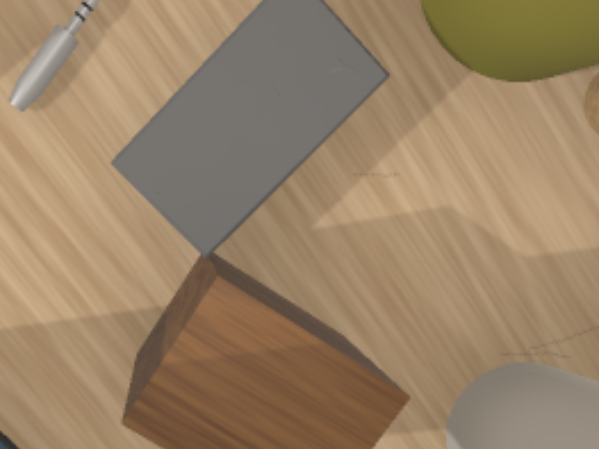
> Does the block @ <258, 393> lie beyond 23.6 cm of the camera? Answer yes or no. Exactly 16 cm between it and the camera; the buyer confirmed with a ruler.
no
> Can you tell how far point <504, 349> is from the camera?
The camera is 25 cm from point <504, 349>.
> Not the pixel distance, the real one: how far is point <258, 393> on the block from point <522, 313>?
I get 13 cm.
